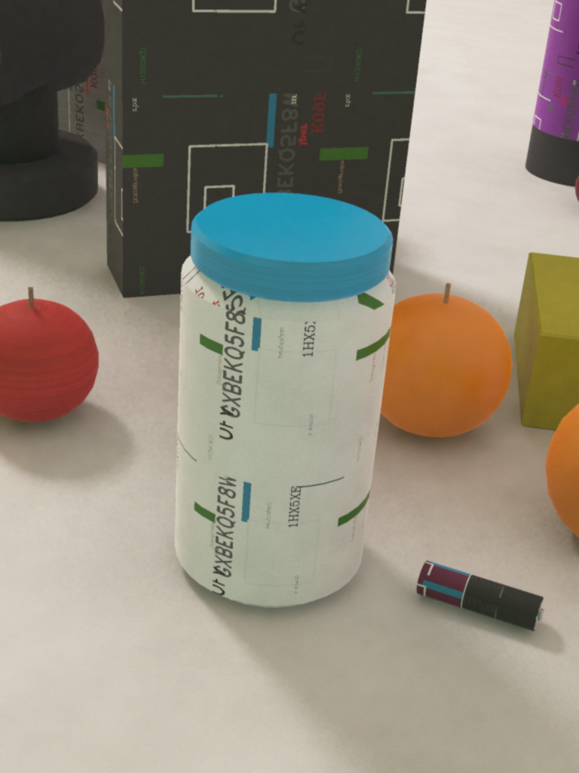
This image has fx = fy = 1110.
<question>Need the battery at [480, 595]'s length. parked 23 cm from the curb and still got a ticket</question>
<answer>Roughly 5.1 cm at its longest.</answer>
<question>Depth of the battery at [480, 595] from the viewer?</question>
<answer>I'd estimate 44.8 cm.</answer>
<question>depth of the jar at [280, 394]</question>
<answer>Maybe 39.6 cm.</answer>
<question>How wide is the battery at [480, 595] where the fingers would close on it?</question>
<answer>Maybe 1.4 cm.</answer>
